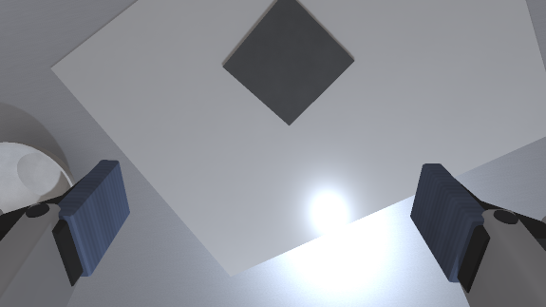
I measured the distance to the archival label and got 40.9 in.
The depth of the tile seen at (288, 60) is 13.9 in.
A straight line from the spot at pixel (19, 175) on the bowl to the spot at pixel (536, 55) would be 24.2 in long.
